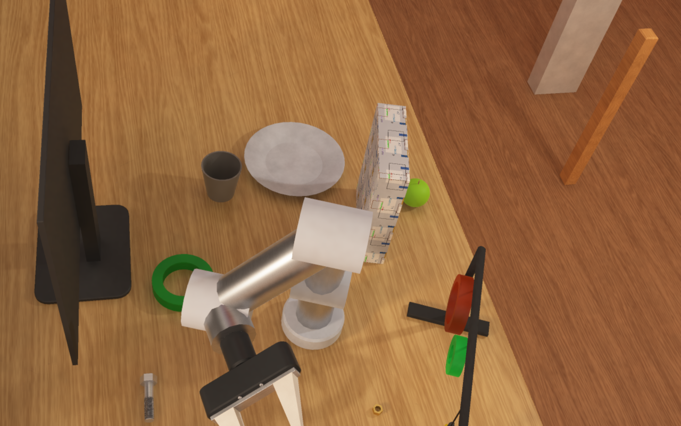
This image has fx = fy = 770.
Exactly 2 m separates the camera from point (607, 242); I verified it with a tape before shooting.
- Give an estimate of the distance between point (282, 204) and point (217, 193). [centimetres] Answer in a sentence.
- The direct distance between point (282, 204) and point (217, 193) works out to 10.8 centimetres.
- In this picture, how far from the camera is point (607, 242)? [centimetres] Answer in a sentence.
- In camera coordinates, point (607, 242) has a depth of 200 centimetres.
